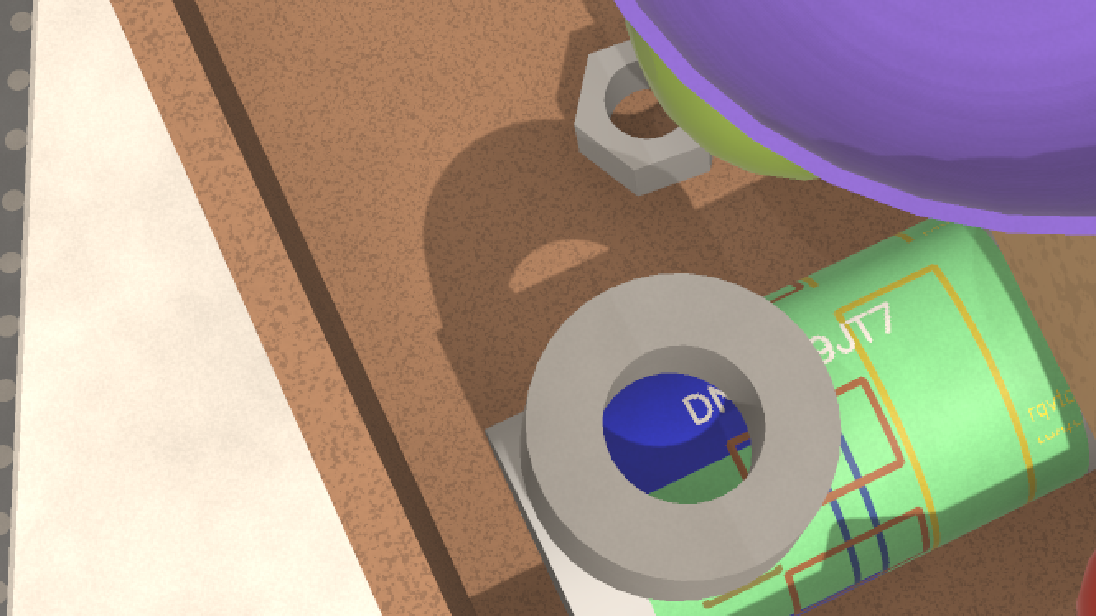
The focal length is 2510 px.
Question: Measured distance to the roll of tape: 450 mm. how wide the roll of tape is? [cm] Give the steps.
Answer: Depth ≈ 45.0 cm (given)
Endpoints: (536, 366), (819, 508)
Apparent span = √((819 - 536)² + (508 - 366)²) = 317 px
True span = depth · apparent span / focal length = 45.0 · 317 / 2510 = 5.7 cm
